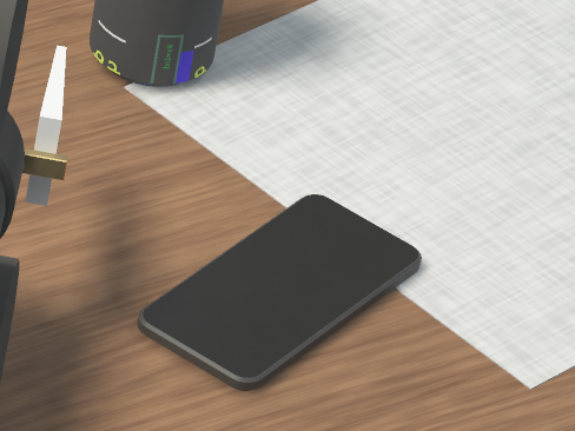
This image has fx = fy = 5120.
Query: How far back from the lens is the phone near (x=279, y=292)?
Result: 8.4ft.
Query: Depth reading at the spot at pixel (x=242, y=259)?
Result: 8.5ft.
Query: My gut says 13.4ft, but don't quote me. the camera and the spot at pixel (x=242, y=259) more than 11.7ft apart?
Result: No.
